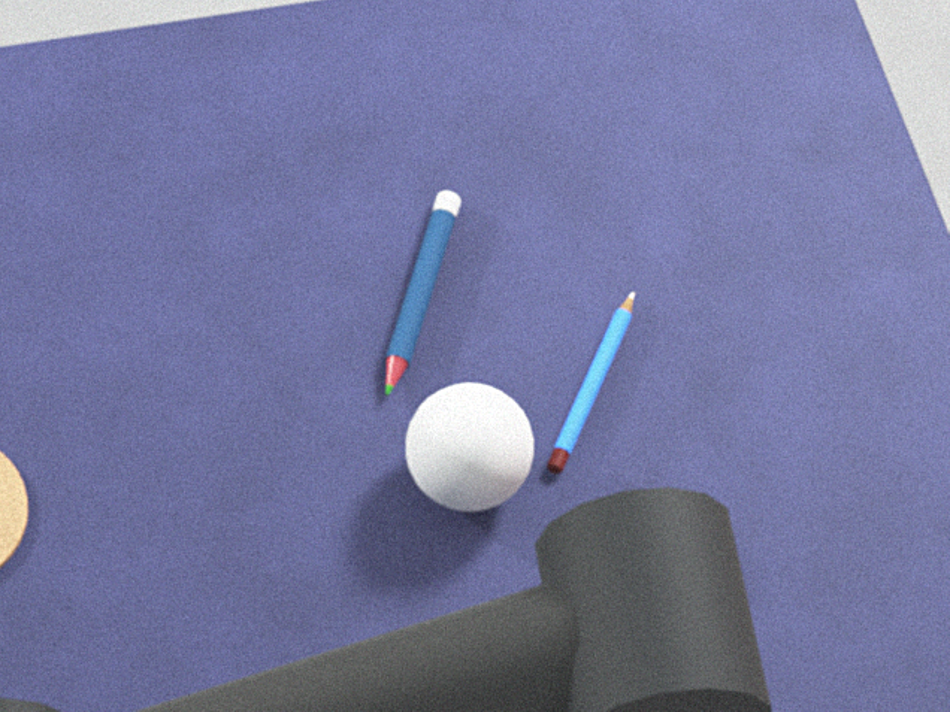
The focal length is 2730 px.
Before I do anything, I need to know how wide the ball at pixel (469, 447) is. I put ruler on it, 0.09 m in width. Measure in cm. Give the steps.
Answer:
Physical size = 9.0 cm (given)
Answer: 9.0 cm
